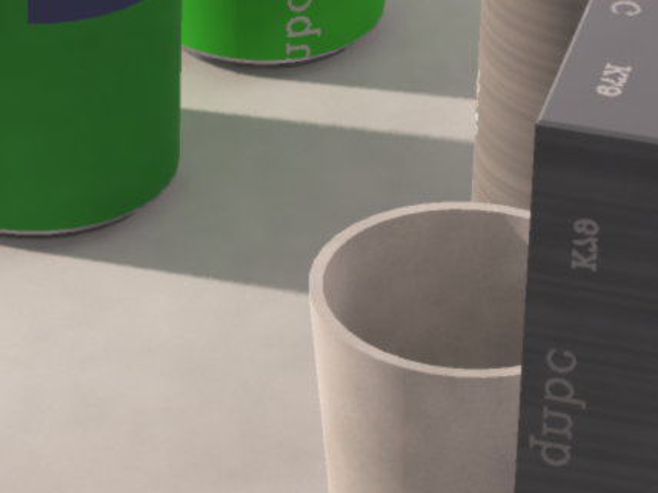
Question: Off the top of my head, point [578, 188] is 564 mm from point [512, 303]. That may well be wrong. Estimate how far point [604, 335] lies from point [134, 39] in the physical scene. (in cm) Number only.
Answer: 32.8

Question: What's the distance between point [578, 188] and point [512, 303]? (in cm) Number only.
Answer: 19.9

